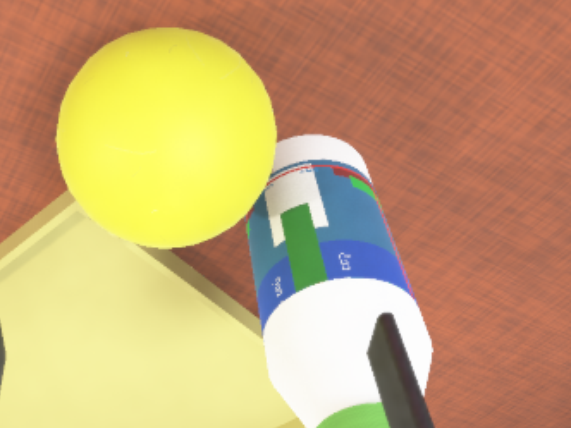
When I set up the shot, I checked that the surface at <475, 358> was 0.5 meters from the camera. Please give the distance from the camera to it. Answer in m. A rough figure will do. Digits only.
0.5

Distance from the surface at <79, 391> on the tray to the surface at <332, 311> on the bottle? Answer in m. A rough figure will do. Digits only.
0.26

